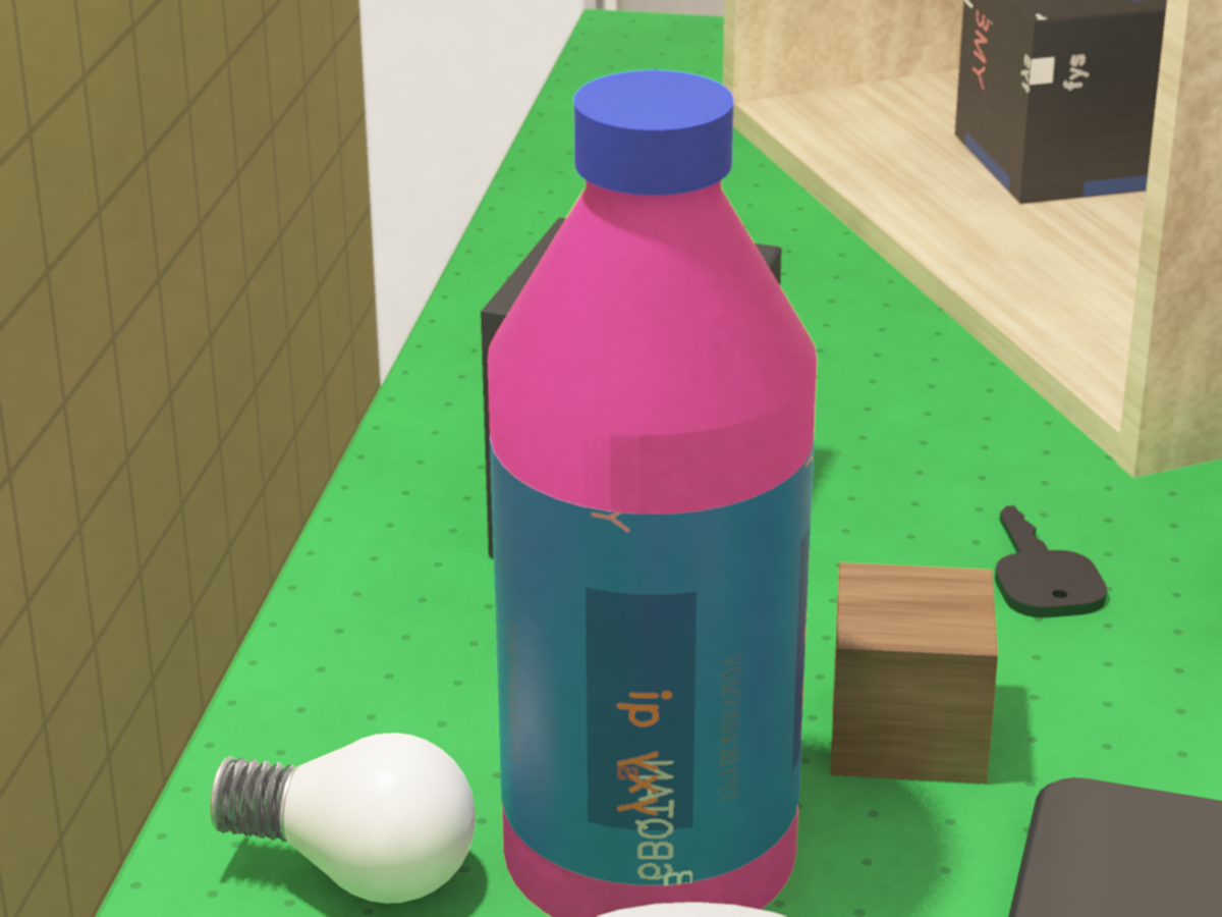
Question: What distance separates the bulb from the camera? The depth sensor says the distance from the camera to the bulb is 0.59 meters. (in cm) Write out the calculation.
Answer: Distance = 59.0 cm (your figure)
So the depth is 59.0 cm.
